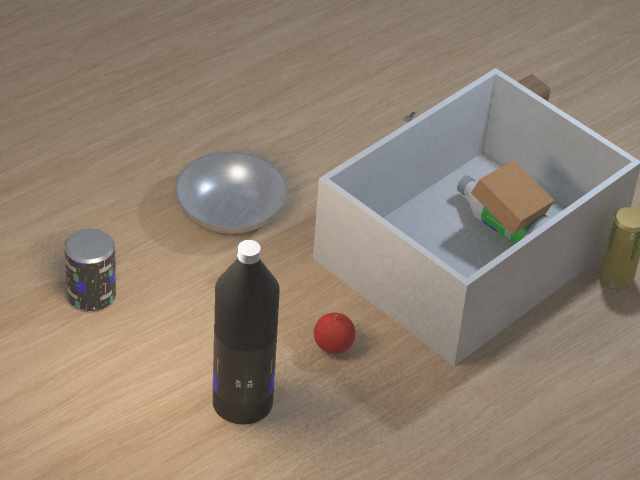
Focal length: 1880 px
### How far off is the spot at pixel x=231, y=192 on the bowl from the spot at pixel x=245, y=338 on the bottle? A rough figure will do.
0.5 metres

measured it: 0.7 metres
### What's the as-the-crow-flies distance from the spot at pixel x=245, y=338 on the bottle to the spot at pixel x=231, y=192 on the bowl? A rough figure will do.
0.7 metres

